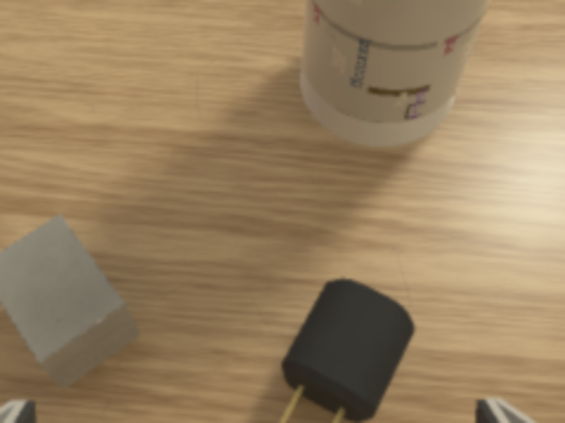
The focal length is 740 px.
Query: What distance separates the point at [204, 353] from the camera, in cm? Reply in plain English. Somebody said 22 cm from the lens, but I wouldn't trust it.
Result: The point at [204, 353] sits 23 cm from the camera.
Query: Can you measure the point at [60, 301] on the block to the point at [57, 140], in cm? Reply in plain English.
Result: Measured point to point, the point at [60, 301] on the block and the point at [57, 140] are 7.9 cm apart.
